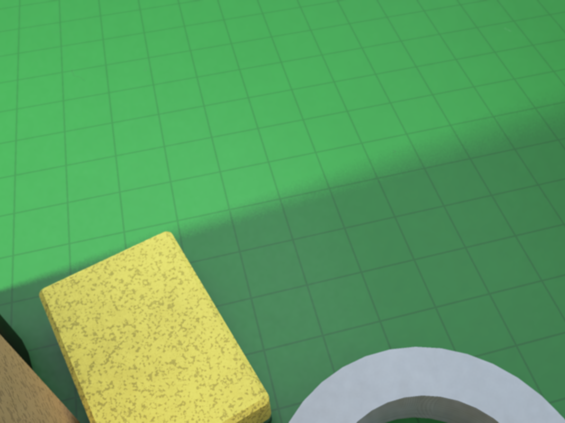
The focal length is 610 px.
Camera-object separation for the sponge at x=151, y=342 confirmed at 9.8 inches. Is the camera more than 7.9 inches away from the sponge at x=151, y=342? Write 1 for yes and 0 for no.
1
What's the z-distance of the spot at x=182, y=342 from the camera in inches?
9.8 inches
